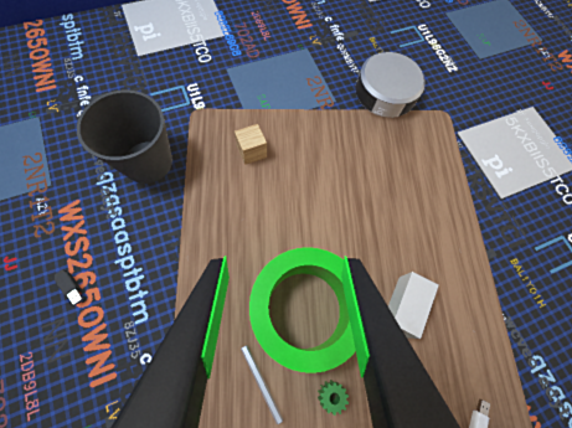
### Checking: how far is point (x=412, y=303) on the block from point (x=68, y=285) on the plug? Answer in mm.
343 millimetres

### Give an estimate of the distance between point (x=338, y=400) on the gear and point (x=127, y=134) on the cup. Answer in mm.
362 millimetres

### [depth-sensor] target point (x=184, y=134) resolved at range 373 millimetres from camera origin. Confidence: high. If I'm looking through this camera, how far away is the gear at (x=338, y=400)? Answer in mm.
272 millimetres

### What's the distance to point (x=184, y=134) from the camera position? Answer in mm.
373 millimetres

